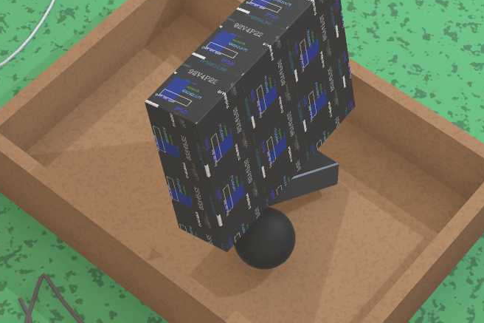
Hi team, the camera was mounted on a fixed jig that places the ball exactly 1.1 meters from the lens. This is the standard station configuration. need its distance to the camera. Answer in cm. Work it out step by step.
Depth = 110.0 cm (as stated)
Answer: 110.0 cm
